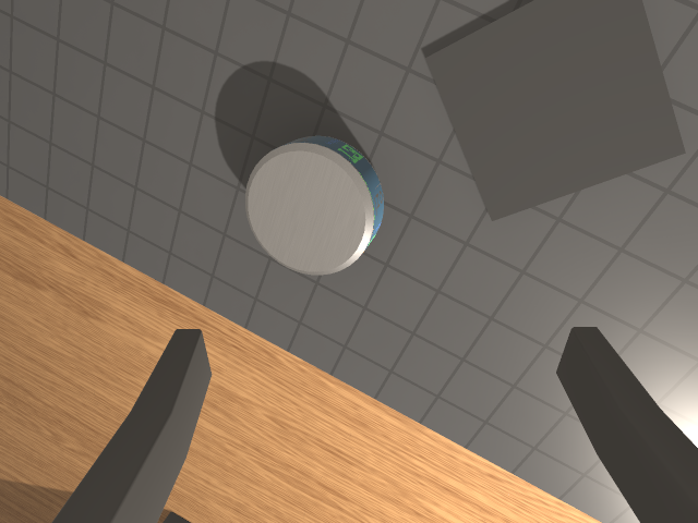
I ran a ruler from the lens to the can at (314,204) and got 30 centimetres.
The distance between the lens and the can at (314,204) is 30 centimetres.
